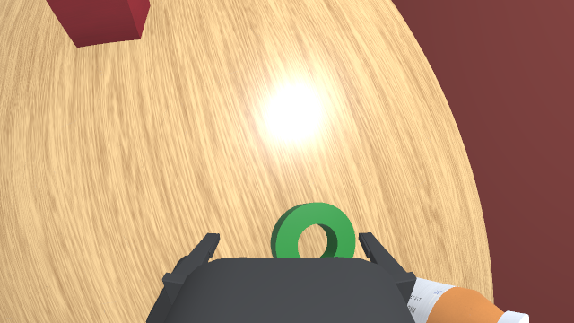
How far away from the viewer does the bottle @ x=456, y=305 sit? 105 millimeters
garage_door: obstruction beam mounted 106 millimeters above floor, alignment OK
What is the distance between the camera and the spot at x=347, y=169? 214 millimeters
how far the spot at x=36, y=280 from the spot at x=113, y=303 86 millimeters
